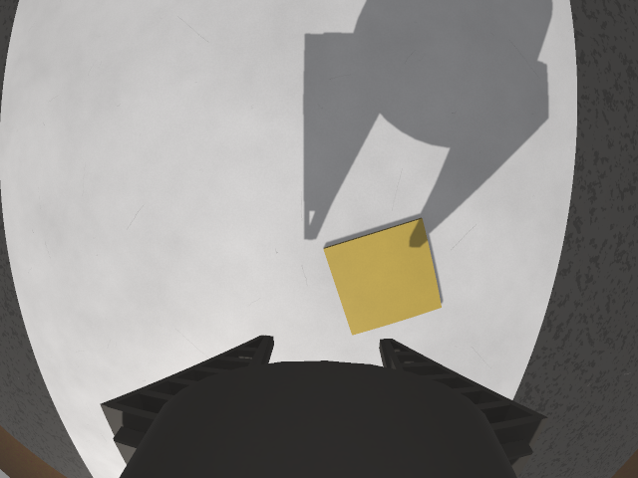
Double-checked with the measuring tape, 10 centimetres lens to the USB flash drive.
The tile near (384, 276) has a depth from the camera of 15.5 centimetres.
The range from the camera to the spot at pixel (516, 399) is 17.9 centimetres.
